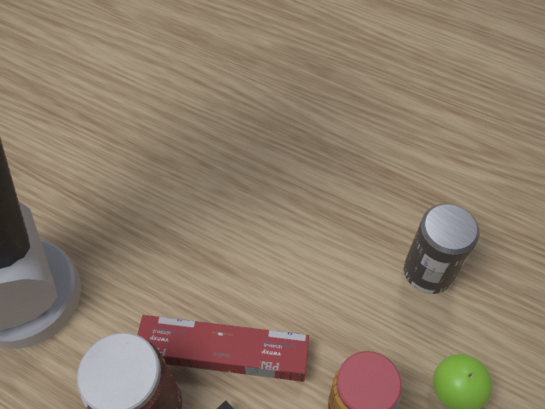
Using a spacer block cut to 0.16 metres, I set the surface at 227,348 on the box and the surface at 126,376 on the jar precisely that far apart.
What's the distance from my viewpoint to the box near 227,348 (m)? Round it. 0.73
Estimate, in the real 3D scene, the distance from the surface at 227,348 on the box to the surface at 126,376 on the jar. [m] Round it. 0.16
